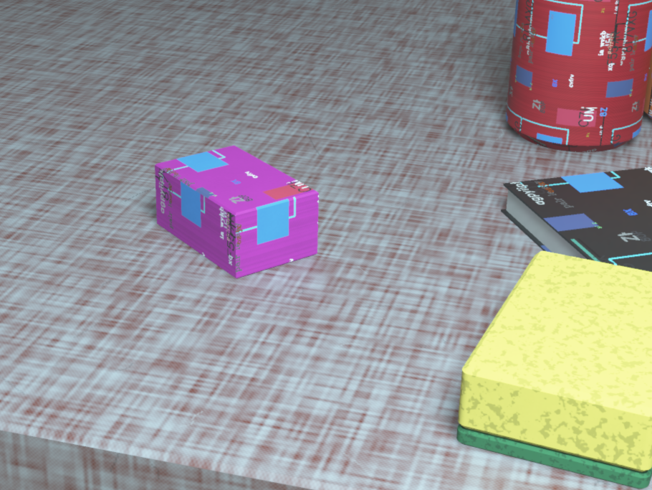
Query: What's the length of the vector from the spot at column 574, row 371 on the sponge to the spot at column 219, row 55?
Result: Around 44.9cm.
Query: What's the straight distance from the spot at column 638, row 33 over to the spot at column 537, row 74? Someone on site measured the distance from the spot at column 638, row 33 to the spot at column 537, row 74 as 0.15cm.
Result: About 5.4cm, going by the photo. Is 0.15cm a typo?
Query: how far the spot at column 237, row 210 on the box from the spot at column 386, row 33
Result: Around 37.2cm.
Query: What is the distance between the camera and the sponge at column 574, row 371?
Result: Around 41.1cm.
